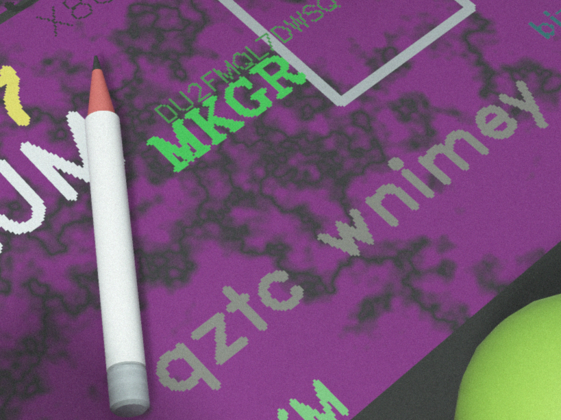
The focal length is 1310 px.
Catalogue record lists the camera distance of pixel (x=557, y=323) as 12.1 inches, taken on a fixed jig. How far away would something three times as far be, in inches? Going by the figure you gave, it's 36.3 inches.
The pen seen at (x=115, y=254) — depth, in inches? It's 14.4 inches away.
